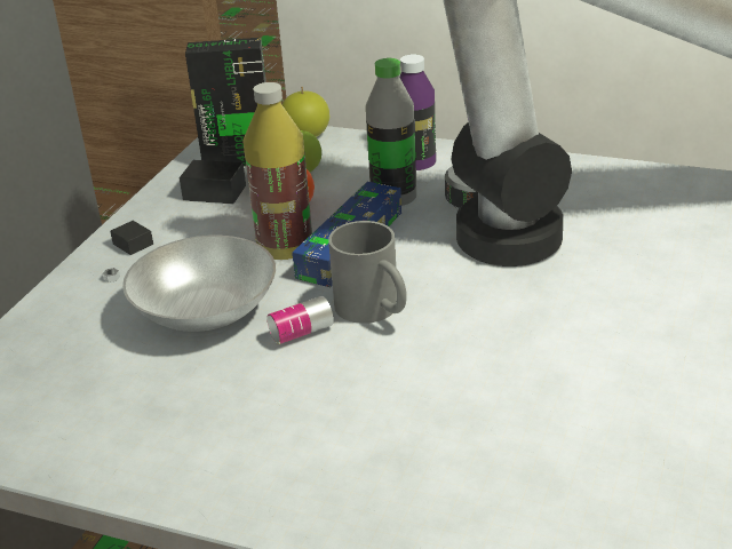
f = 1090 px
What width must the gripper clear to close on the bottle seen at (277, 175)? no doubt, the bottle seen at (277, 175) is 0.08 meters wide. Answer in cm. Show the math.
Actual size ≈ 8.0 cm (from the question)
There's nothing to calculate: the width is 8.0 cm.
